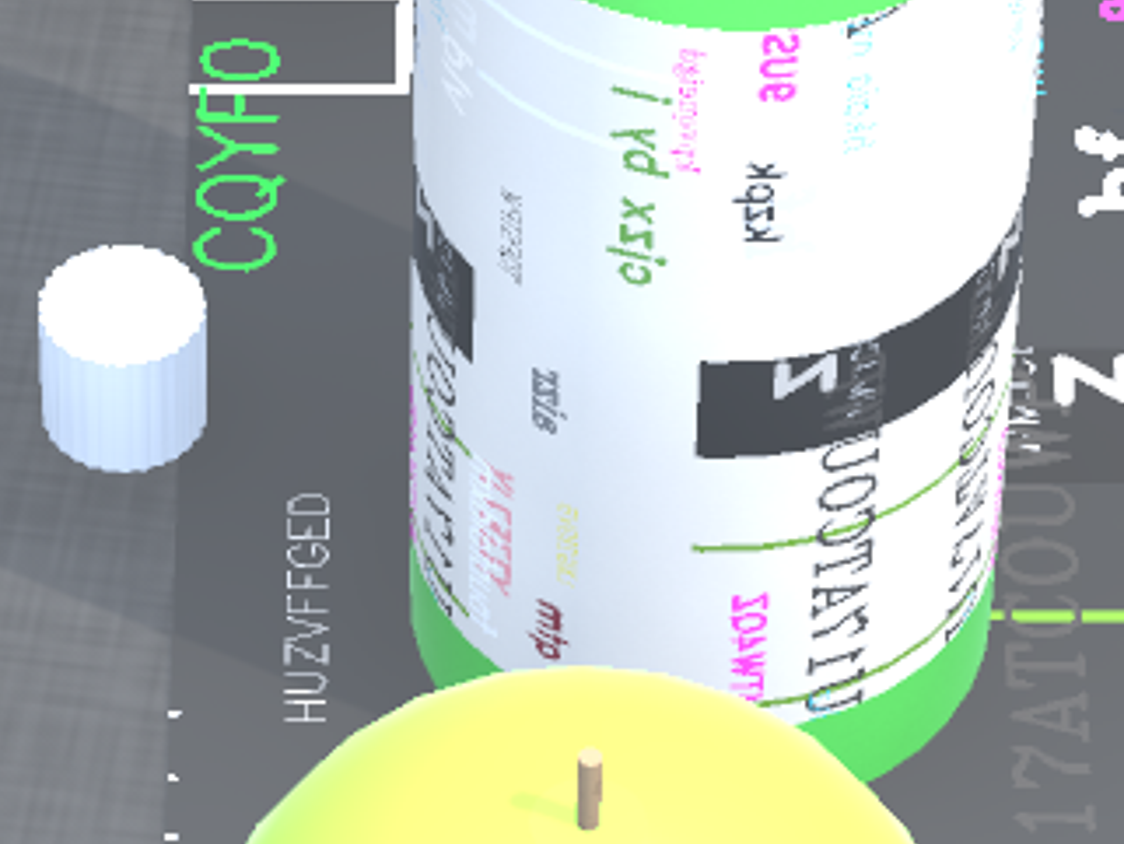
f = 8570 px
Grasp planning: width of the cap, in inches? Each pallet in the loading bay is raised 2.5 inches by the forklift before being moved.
approx. 0.8 inches

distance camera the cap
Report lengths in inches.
approx. 39.3 inches

